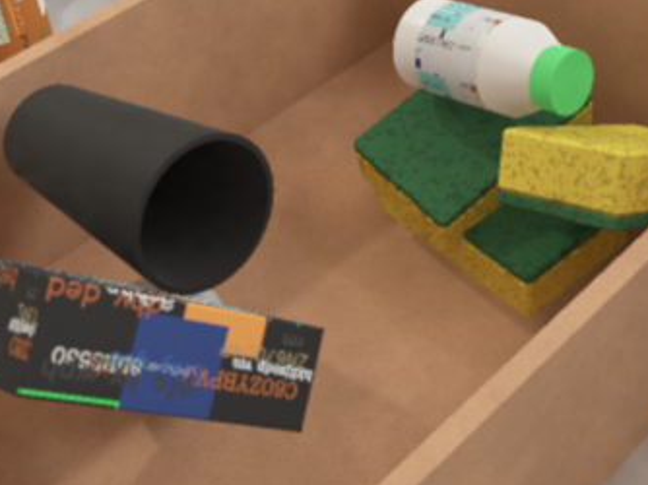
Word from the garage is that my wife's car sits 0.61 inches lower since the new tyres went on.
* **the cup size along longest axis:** 4.9 inches
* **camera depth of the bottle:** 22.7 inches
